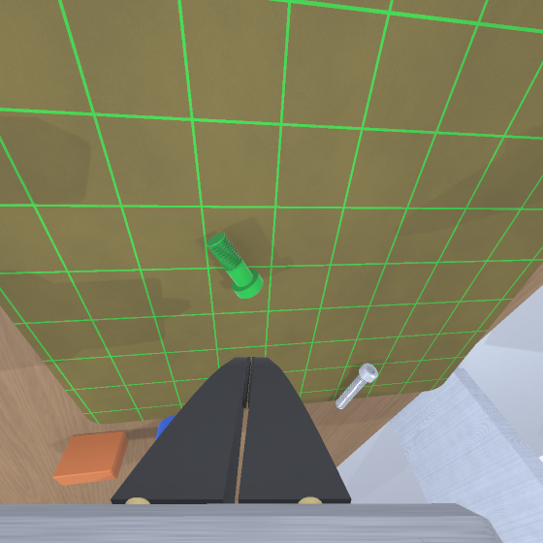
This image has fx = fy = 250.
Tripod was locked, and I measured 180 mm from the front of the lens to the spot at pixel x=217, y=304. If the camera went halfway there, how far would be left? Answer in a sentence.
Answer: It works out to 90 mm.
